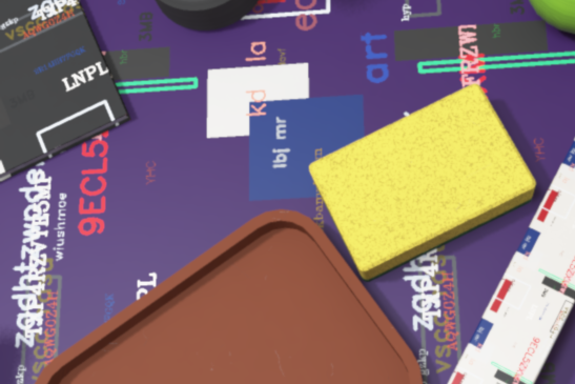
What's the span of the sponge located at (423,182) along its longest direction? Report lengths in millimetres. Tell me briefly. close to 113 mm
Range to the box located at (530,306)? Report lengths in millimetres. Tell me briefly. Looks like 542 mm.
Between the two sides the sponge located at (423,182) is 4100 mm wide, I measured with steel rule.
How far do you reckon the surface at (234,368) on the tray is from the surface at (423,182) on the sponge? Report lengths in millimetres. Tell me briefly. About 154 mm.
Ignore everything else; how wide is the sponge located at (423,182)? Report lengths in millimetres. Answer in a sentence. I think there's been a mix-up: it looks like 76 mm, not 4100 mm.
